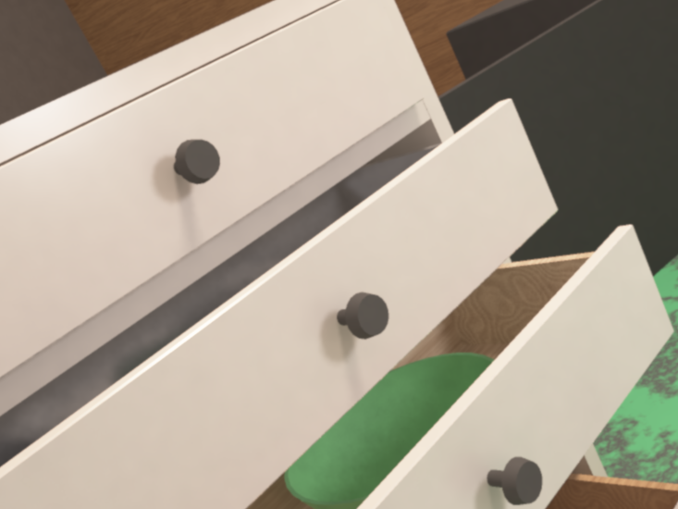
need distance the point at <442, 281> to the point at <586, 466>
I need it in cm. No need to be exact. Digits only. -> 35
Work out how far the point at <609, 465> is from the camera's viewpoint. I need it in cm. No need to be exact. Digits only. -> 94
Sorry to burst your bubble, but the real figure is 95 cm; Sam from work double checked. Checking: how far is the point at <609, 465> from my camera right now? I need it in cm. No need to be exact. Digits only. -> 95
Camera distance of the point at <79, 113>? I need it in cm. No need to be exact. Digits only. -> 52
